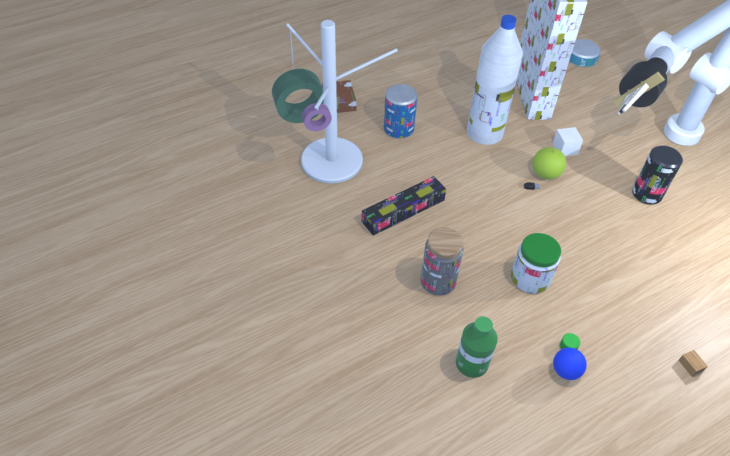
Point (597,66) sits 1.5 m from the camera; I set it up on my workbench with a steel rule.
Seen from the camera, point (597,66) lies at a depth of 1.5 m.
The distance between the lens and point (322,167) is 1.26 m.
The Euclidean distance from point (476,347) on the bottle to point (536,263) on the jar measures 0.19 m.
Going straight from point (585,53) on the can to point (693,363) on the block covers 0.77 m.
